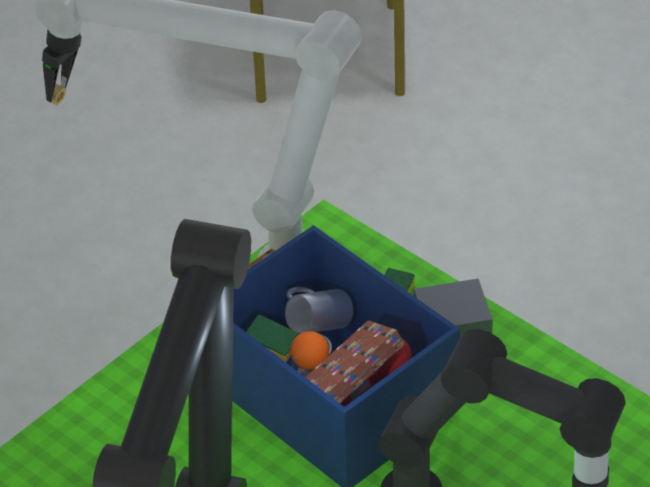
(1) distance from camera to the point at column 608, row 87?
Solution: 6.52 m
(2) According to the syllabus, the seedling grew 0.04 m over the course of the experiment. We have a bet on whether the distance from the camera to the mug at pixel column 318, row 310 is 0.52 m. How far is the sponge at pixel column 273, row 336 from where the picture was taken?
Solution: 4.56 m
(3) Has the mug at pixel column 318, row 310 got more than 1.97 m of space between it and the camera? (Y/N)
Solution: Y
